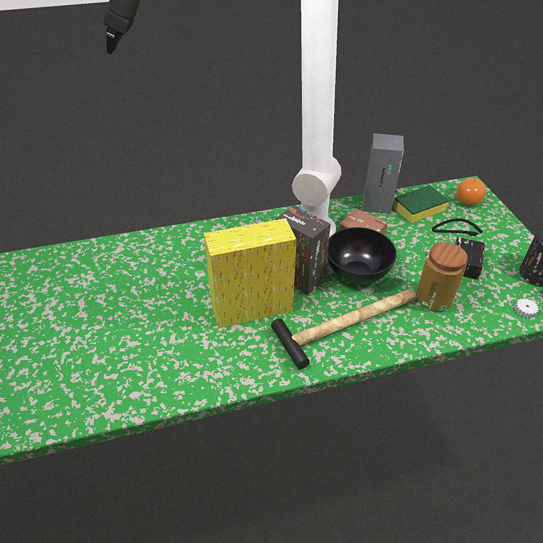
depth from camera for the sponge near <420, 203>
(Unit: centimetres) 129.1 centimeters
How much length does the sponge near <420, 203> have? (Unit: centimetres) 12.1 centimeters
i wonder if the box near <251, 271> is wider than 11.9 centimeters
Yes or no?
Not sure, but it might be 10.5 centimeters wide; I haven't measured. yes
